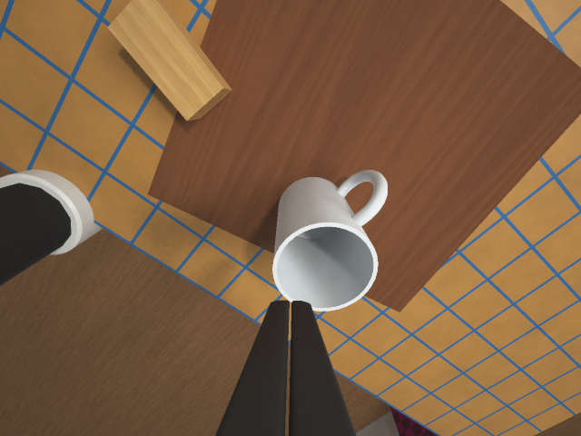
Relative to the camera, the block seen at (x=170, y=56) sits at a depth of 0.2 meters.
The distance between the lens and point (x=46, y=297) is 1.34 meters.
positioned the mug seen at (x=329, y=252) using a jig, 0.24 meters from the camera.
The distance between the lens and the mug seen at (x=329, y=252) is 0.24 meters.
